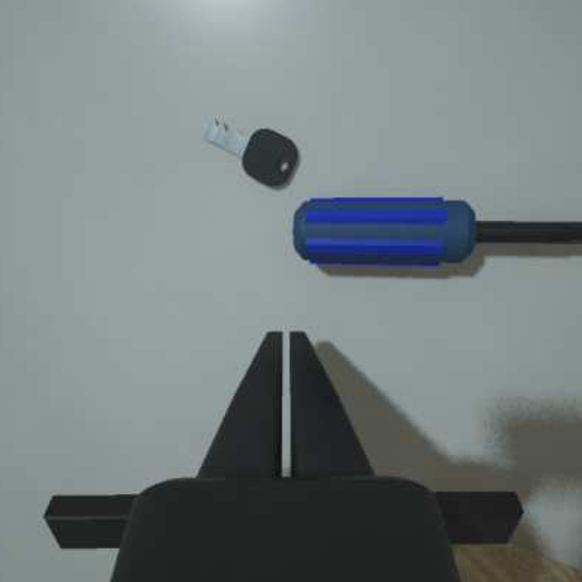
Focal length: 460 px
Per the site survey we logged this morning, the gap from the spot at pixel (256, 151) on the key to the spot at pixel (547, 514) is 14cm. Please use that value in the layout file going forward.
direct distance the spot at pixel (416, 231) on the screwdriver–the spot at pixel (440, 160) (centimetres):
2.4
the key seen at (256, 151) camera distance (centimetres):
12.6
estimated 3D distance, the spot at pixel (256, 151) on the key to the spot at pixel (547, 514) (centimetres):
14
